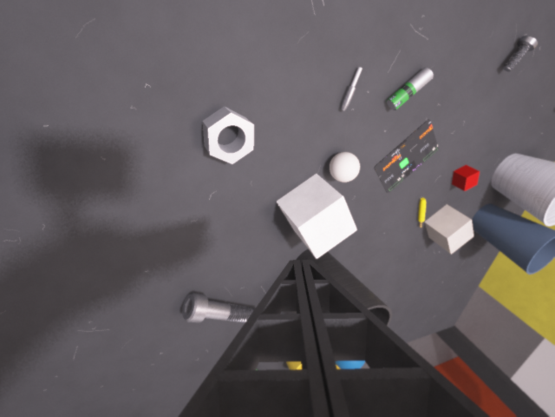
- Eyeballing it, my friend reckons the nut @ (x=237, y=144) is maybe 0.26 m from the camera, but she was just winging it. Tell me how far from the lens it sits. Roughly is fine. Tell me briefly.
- 0.28 m or so.
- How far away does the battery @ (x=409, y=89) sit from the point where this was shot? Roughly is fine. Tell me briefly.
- It's about 0.33 m away.
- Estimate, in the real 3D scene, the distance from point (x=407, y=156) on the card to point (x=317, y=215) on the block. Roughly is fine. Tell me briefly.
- Roughly 0.16 m in a straight line.
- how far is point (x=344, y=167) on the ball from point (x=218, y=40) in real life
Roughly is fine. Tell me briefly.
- 0.16 m
